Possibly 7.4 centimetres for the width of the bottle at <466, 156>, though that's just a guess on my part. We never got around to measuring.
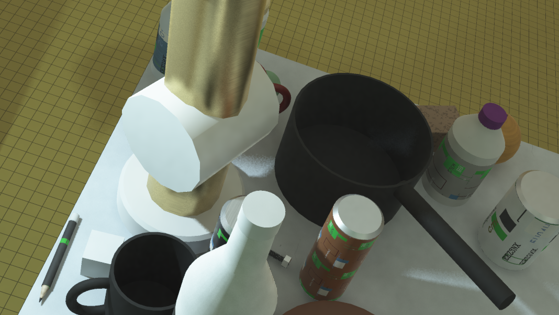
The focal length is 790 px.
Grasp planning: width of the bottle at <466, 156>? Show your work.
Depth ≈ 93.8 cm
Endpoints: (444, 137), (490, 168)
Apparent span = √((490 - 444)² + (168 - 137)²) = 55 px
Actual span = depth × apparent span / focal length = 93.8 × 55 / 790 = 6.5 cm
